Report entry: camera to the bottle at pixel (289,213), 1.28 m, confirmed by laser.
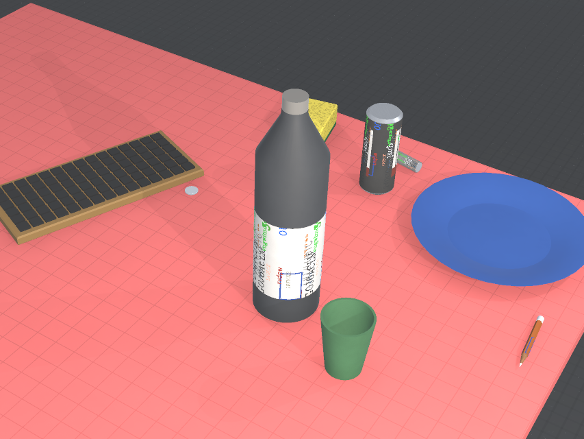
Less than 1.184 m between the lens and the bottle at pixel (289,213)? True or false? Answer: false
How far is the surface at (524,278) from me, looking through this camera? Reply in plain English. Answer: Relative to the camera, the surface at (524,278) sits at a depth of 1.478 m.
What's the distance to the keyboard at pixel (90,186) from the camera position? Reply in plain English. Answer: The keyboard at pixel (90,186) sits 1.61 m from the camera.
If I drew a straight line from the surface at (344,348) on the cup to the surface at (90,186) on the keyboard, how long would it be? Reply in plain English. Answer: Between the surface at (344,348) on the cup and the surface at (90,186) on the keyboard, the distance is 0.572 m.
